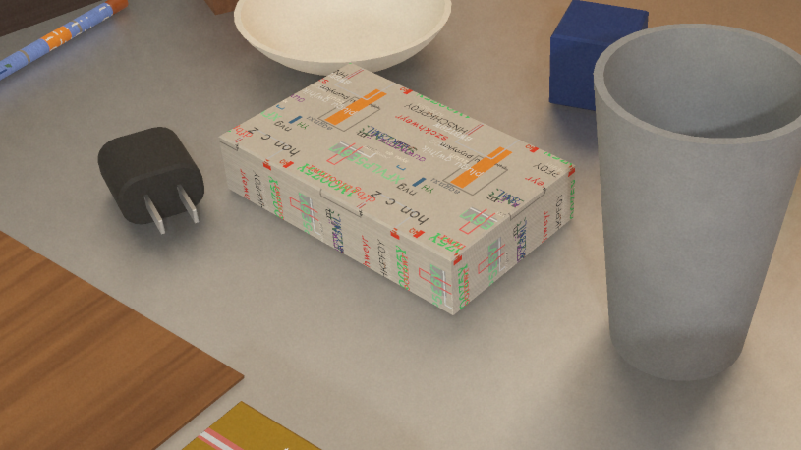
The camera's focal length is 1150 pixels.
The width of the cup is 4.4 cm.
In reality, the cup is 4.4 cm wide.
